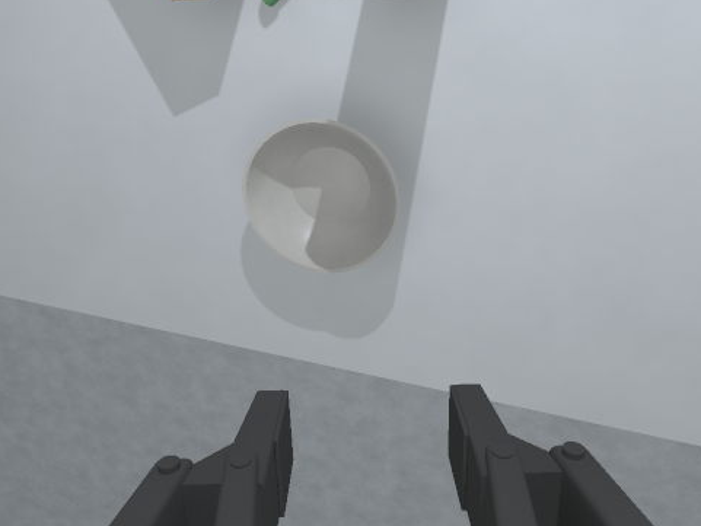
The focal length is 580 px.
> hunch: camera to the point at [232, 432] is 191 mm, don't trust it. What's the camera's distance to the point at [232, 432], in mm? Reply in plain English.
About 1767 mm.
